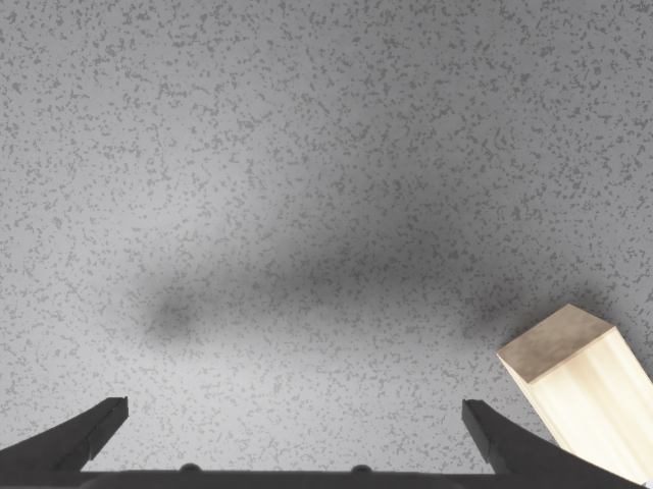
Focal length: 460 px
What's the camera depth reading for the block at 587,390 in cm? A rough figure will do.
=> 15 cm
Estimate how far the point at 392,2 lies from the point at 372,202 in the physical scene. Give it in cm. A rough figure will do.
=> 7 cm
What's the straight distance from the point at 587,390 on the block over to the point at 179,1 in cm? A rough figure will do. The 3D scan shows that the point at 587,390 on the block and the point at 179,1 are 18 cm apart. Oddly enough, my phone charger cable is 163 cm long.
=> 18 cm
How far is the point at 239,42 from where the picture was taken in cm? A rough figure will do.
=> 15 cm
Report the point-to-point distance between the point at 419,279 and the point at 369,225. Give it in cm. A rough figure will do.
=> 3 cm
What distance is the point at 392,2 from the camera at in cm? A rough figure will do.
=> 15 cm
